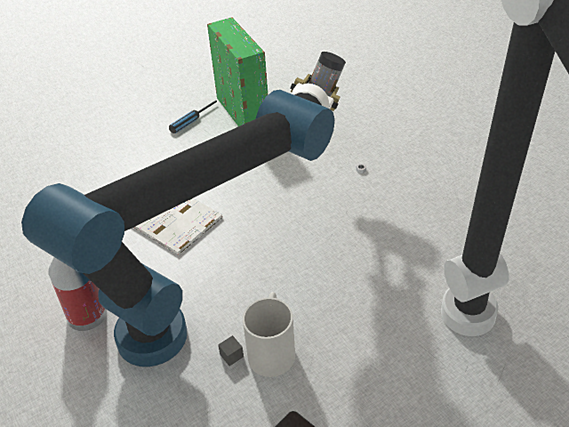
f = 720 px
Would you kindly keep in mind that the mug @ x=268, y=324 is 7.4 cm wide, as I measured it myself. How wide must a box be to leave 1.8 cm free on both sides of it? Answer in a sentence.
Going by the figure you gave, it's 11 cm.
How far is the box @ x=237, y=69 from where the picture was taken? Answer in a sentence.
Along the camera's viewing axis, the box @ x=237, y=69 is 152.7 cm out.
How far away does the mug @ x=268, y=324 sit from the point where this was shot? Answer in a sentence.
Along the camera's viewing axis, the mug @ x=268, y=324 is 120 cm out.
